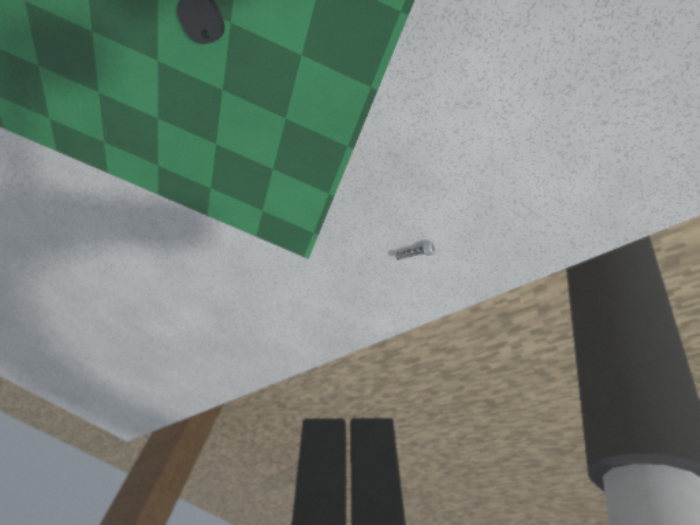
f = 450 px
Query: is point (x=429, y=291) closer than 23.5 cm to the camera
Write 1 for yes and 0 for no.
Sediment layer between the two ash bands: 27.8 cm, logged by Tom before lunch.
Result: 0
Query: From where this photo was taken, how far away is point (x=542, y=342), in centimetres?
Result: 133.3 cm
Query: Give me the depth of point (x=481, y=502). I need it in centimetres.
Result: 233.2 cm
